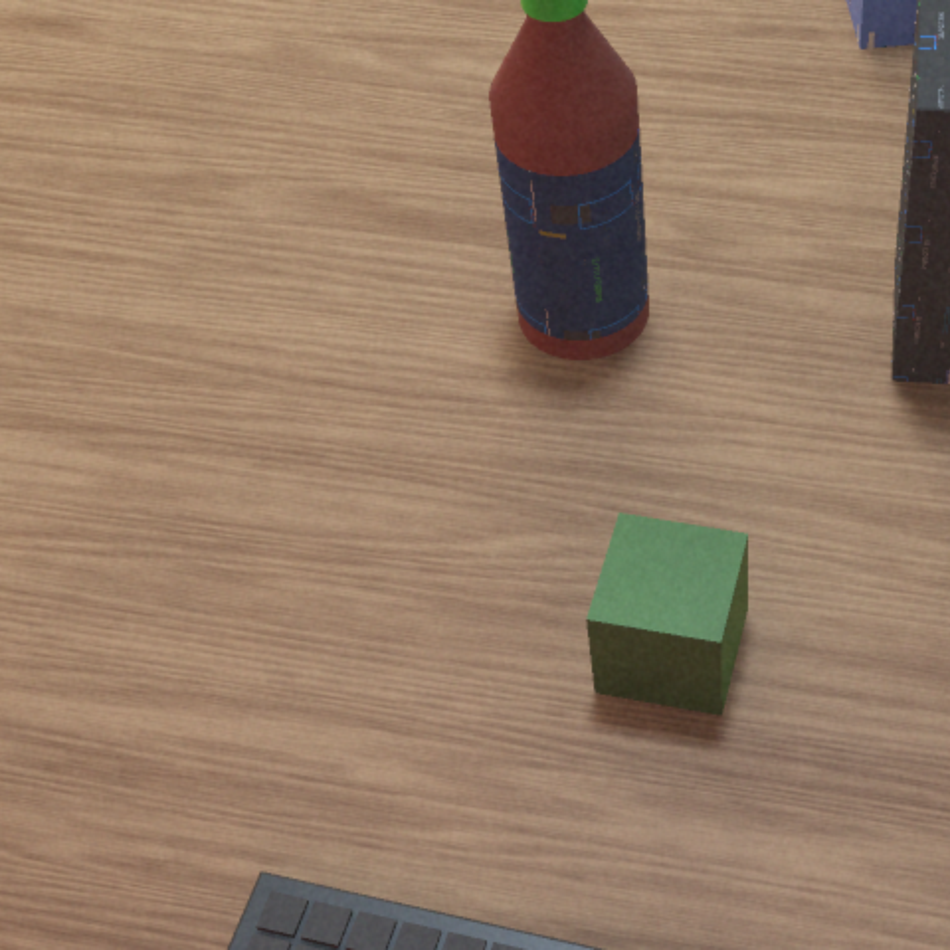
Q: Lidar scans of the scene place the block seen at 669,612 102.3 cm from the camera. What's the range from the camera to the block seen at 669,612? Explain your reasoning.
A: Depth = 102.3 cm (from the question)
Answer: 102.3 cm
